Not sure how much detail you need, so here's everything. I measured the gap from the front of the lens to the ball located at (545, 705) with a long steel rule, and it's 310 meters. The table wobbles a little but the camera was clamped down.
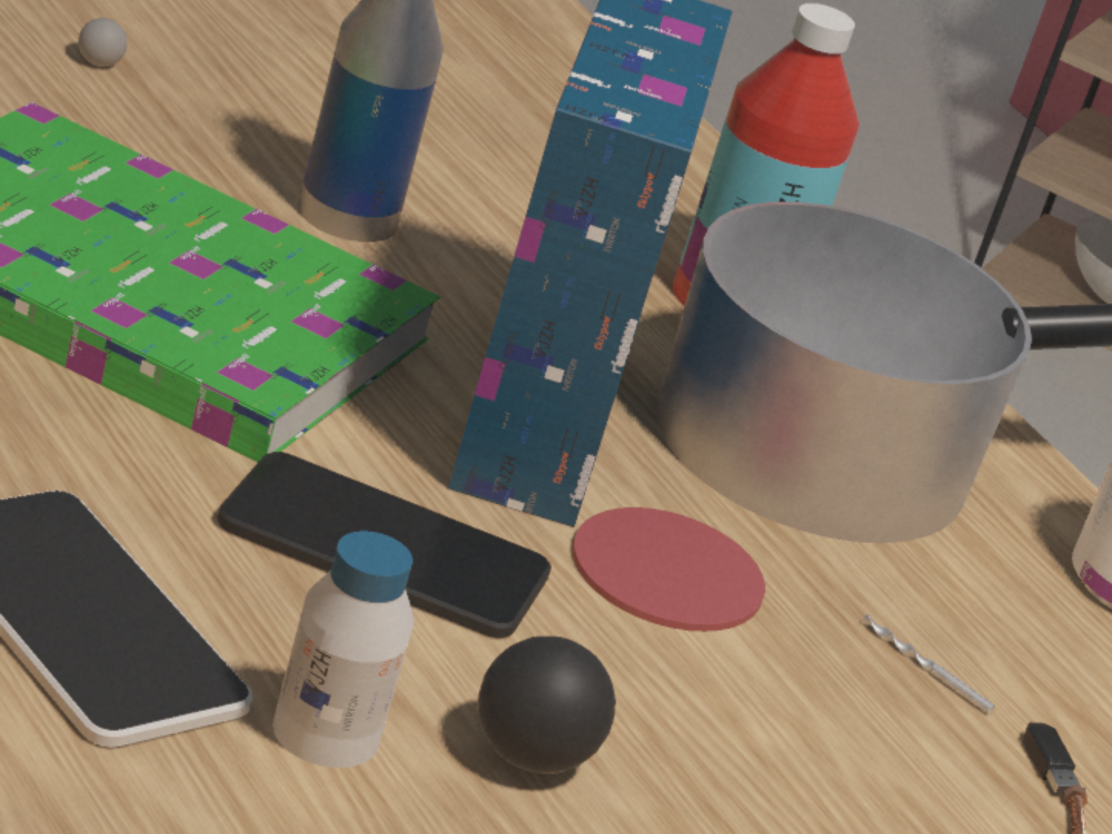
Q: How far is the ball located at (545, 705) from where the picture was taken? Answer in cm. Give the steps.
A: 310 meters can't be right, so I'll go by the picture.
True span ≈ 5.6 cm
Edges: (478, 704), (615, 704)
Span in pixels = 615 - 478 = 137 px
Focal length ≈ 3040 px
Distance = focal length * true span / span in pixels = 3040 * 5.6 / 137 = 124.3 cm
